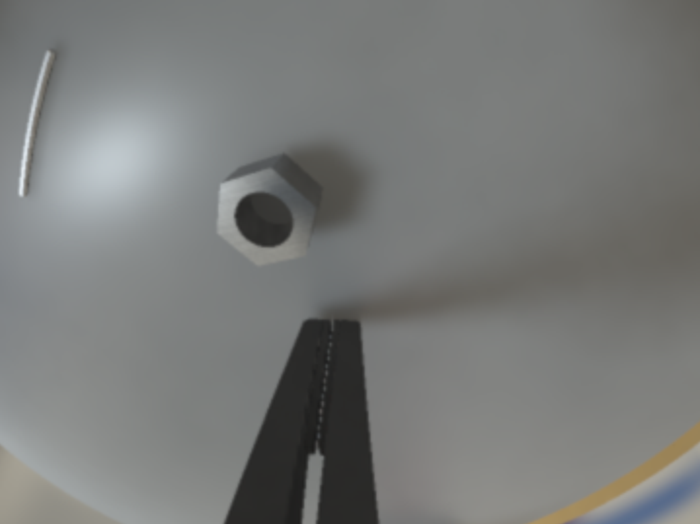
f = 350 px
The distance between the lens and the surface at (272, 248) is 69 mm.
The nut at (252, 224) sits 73 mm from the camera.
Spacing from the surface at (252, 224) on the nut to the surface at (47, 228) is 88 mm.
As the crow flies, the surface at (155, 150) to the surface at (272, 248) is 40 mm.
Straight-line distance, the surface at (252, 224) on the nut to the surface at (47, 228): 88 mm.
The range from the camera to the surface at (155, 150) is 75 mm.
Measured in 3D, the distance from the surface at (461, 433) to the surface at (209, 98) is 156 mm.
